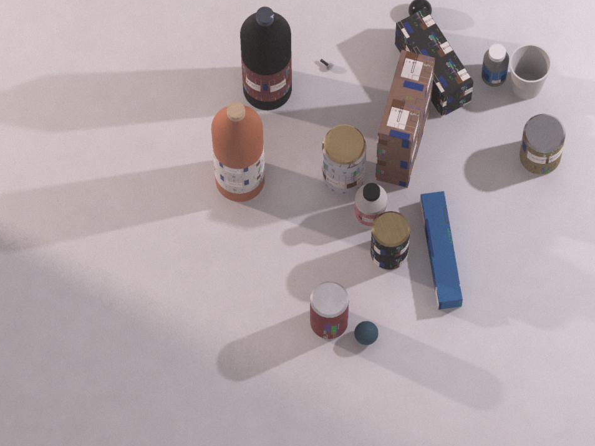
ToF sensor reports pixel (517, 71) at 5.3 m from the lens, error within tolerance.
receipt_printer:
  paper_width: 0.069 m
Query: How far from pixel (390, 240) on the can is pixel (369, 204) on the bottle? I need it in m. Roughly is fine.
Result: Approximately 0.1 m
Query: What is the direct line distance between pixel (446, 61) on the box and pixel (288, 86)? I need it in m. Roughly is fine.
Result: Approximately 0.3 m
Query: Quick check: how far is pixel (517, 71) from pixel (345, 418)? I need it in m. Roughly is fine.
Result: Approximately 0.7 m
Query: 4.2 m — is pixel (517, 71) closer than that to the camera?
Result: No
